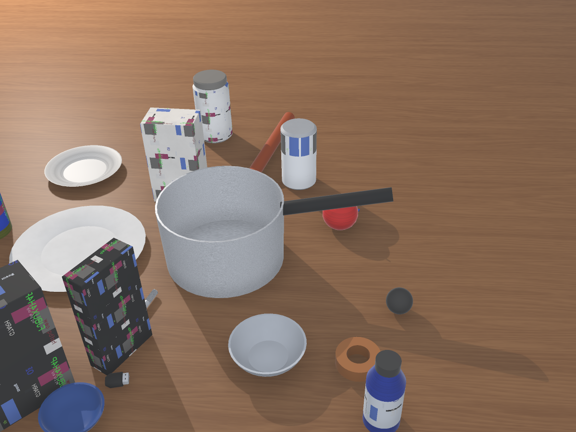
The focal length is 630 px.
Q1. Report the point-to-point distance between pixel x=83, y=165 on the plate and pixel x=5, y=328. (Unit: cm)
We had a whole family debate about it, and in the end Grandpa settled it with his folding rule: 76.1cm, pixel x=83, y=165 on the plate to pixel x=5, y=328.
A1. 76.1

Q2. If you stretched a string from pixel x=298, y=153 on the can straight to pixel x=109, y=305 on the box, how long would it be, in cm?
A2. 60.4

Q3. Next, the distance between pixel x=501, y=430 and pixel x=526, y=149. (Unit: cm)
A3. 88.4

